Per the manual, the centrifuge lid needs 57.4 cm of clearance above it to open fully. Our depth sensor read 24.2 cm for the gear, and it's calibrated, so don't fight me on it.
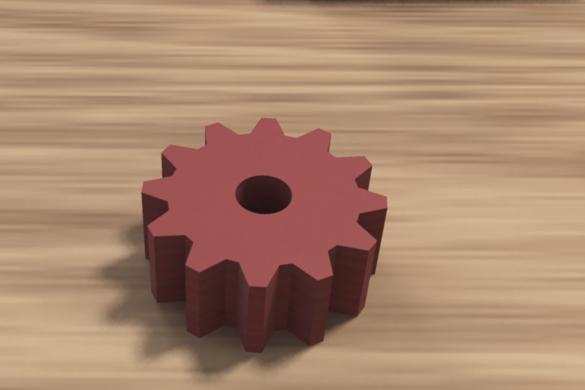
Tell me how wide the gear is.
6.6 cm
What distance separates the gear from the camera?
24.2 cm
